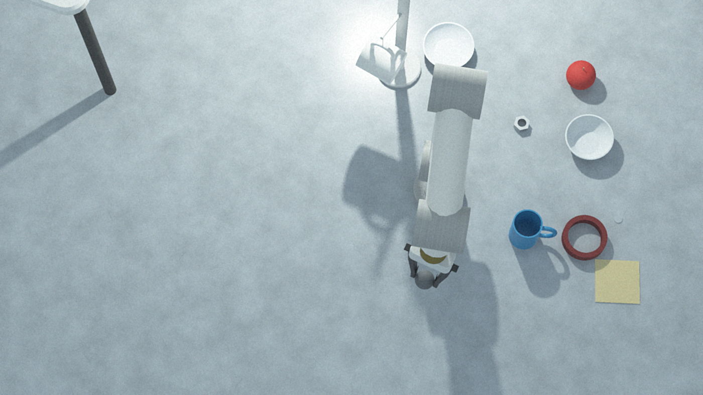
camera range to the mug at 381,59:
3.1 meters
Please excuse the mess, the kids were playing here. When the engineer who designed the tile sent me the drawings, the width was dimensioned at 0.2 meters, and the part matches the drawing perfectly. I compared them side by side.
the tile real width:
0.2 meters
